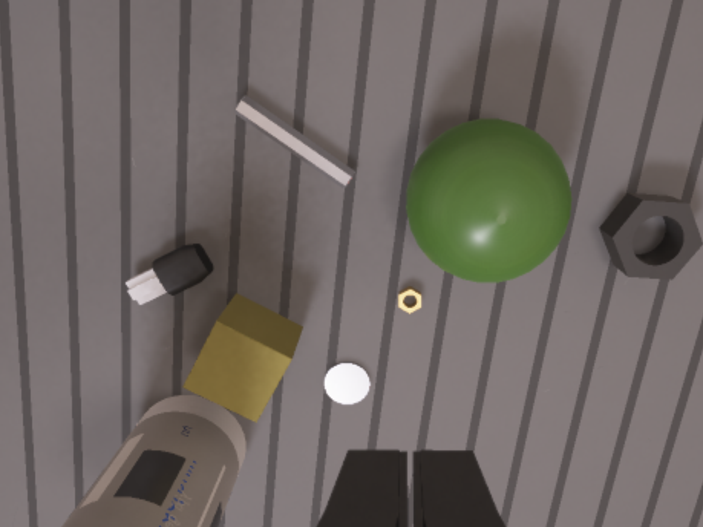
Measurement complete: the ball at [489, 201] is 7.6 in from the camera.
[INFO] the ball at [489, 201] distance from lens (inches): 7.6
